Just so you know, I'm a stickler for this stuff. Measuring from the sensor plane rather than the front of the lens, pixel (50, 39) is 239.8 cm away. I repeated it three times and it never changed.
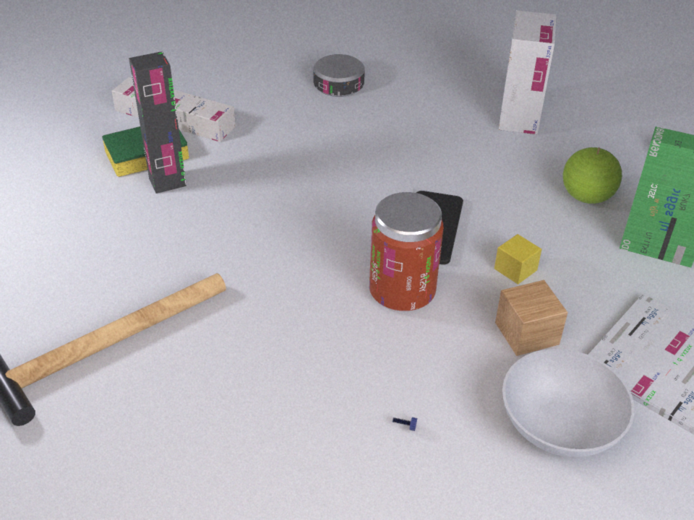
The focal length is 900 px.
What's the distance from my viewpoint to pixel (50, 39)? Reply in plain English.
Pixel (50, 39) has a depth from the camera of 239.8 cm.
